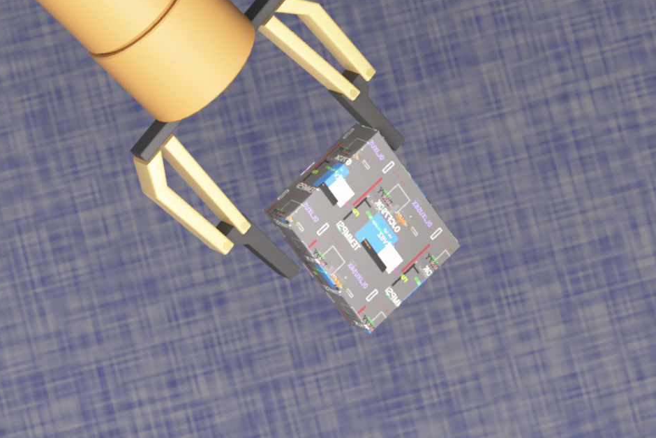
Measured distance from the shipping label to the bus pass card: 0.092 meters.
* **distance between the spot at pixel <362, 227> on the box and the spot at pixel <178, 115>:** 0.14 meters.
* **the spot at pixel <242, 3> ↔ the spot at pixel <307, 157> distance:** 0.11 meters.
